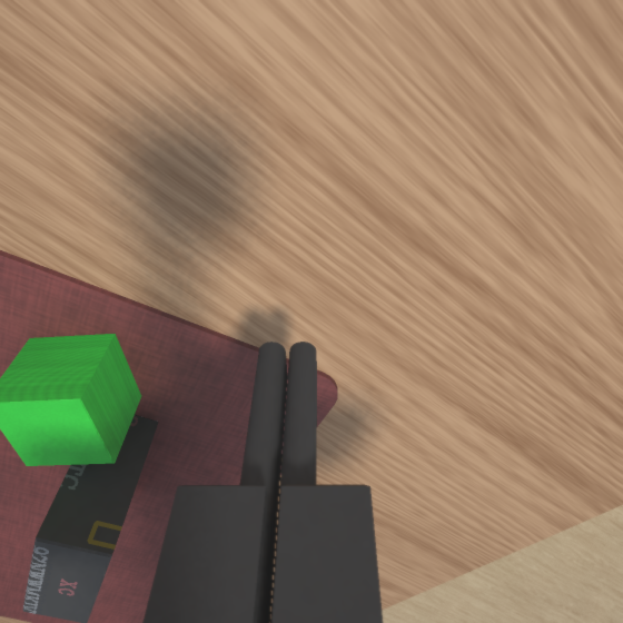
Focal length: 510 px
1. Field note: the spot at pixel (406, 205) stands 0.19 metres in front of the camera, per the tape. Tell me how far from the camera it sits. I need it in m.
0.19 metres
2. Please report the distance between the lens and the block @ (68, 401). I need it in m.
0.2 metres
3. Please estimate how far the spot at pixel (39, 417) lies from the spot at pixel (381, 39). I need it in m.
0.19 metres
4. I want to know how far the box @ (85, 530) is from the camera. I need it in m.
0.21 metres
